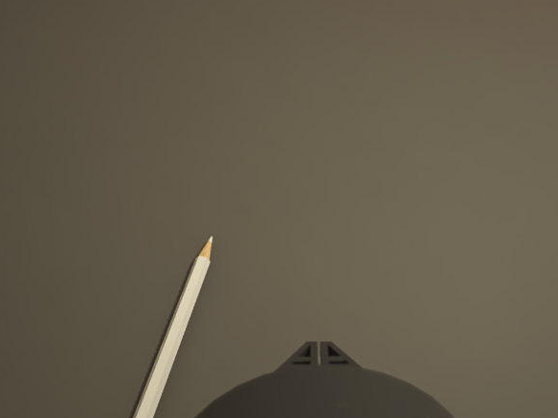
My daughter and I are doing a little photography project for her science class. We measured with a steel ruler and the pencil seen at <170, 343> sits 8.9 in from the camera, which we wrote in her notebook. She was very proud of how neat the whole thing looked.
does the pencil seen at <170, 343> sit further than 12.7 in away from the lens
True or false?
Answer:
False.
